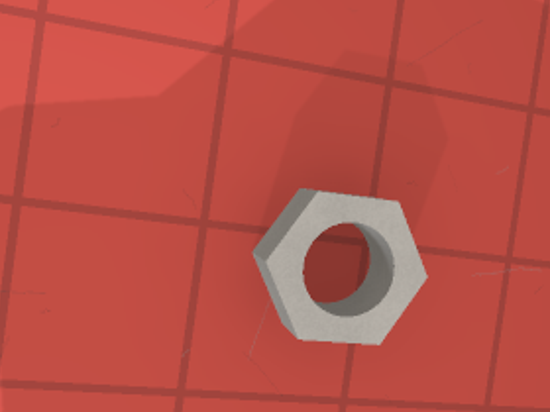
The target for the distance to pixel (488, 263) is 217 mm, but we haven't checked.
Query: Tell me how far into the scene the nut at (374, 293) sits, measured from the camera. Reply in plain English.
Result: Its depth is about 215 mm.
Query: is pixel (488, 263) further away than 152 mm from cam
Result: Yes
